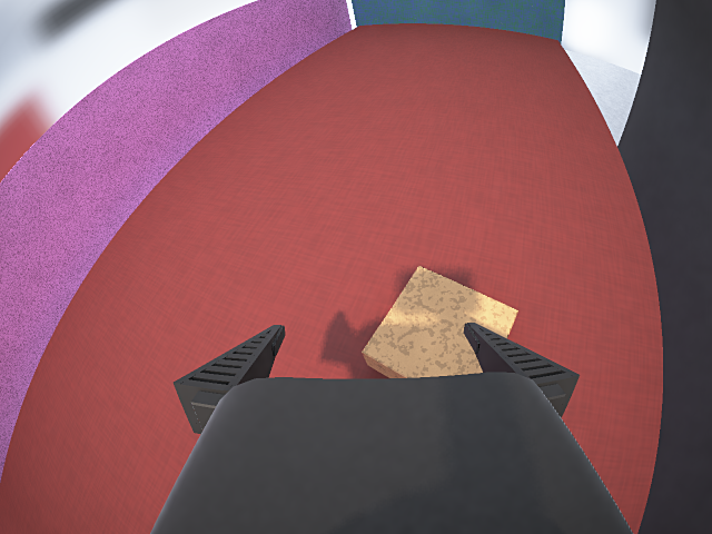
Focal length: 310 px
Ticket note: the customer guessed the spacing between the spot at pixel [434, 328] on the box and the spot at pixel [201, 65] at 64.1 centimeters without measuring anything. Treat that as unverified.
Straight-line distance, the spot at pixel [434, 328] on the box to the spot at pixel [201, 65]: 60.9 centimeters.
